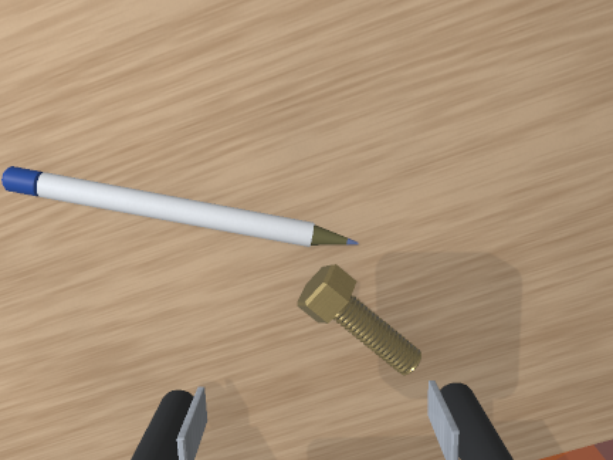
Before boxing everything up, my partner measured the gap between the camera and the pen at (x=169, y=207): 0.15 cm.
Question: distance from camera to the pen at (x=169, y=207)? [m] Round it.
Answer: Roughly 0.15 m. The 0.15 cm figure must have the wrong number or unit.

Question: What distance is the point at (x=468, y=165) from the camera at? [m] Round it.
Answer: 0.15 m

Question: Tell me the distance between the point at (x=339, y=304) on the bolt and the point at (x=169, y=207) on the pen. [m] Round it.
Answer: 0.06 m

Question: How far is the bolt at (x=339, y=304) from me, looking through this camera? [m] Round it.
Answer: 0.15 m

